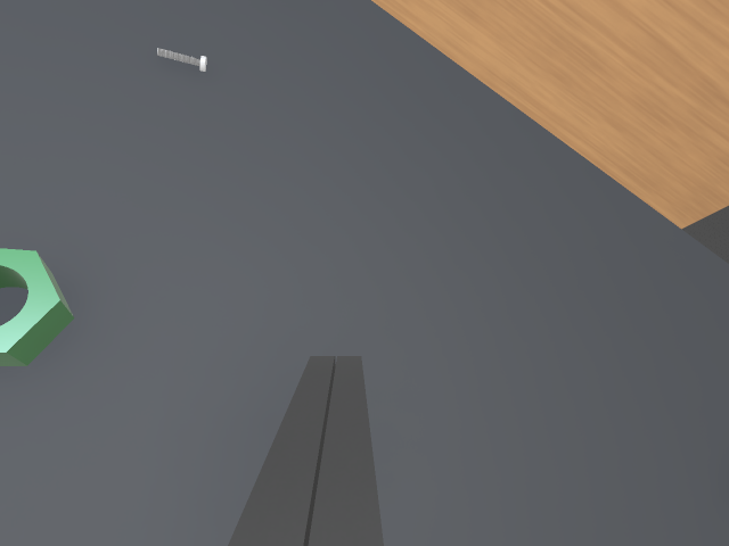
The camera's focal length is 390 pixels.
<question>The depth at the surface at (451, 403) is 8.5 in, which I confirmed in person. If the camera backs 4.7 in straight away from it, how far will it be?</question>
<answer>13.2 in</answer>
